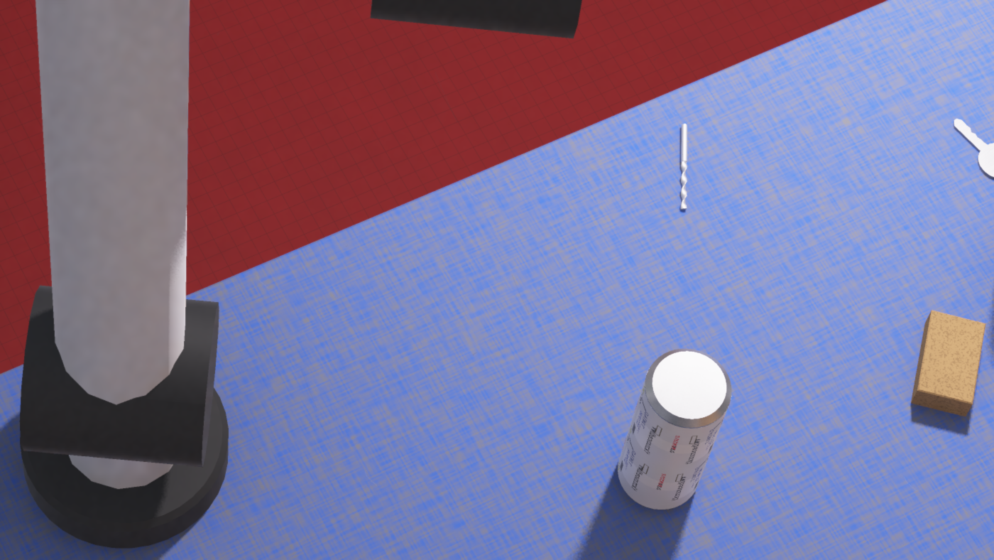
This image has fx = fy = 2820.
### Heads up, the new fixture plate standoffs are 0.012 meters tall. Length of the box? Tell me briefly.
The span of the box along its longest direction is 0.06 meters.

